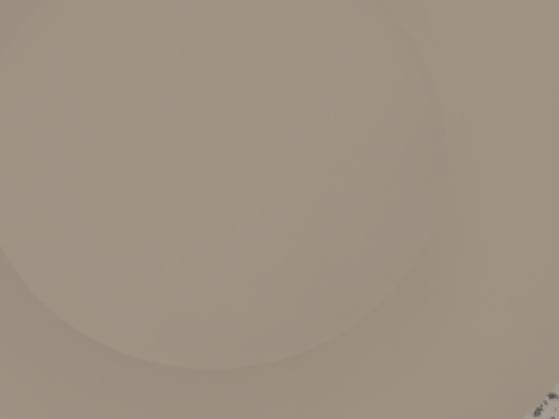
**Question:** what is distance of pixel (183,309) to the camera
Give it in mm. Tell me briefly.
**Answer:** The depth of pixel (183,309) is 197 millimetres.

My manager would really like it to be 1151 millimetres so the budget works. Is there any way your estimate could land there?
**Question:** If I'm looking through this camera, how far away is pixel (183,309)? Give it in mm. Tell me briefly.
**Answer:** The z-distance from the camera to pixel (183,309) is 197 millimetres.

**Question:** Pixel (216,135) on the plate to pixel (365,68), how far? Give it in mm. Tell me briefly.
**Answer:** From pixel (216,135) on the plate to pixel (365,68) it is 28 millimetres.

